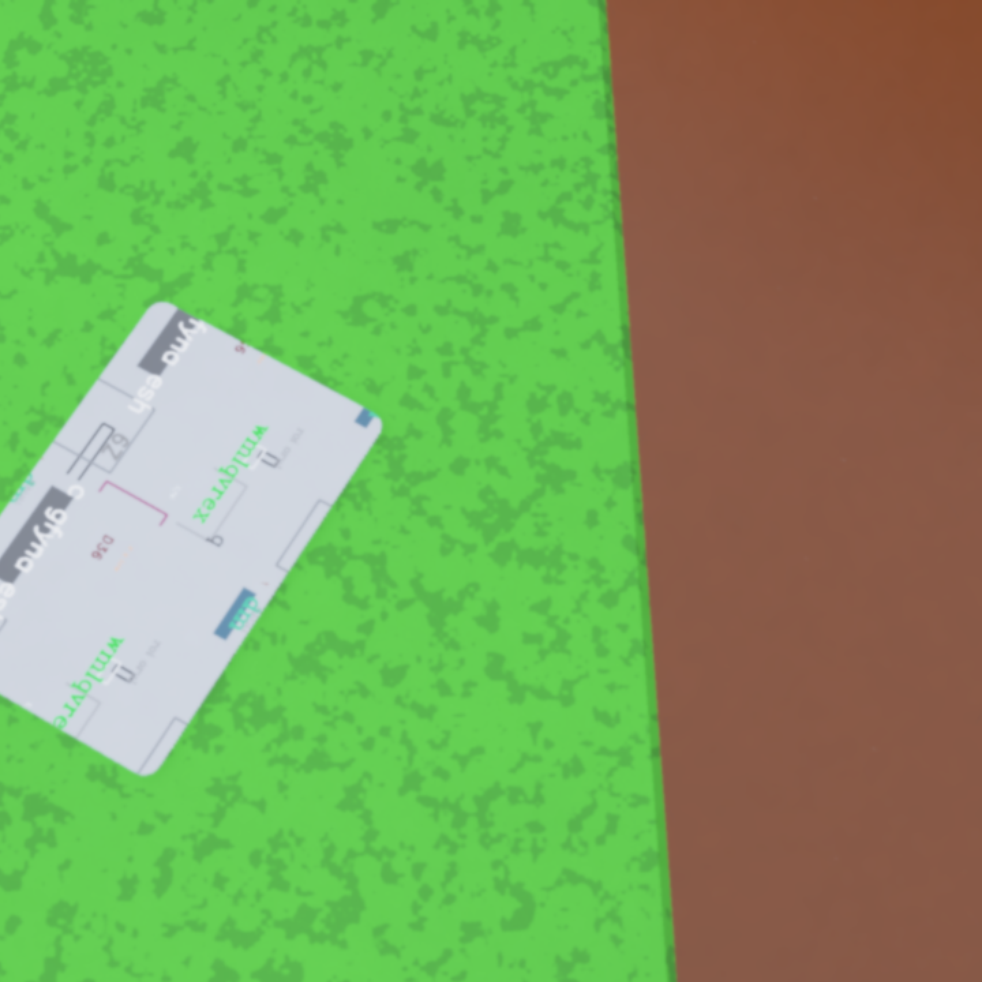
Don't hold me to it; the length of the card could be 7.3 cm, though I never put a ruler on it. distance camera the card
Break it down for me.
Actual size ≈ 8.6 cm
Edge pixels: (30, 711), (265, 356)
Apparent size = √((265 − 30)² + (711 − 356)²) = 426 px
Focal length ≈ 2430 px
Depth = focal length × actual size / apparent size = 2430 × 8.6 / 426 = 49.1 cm
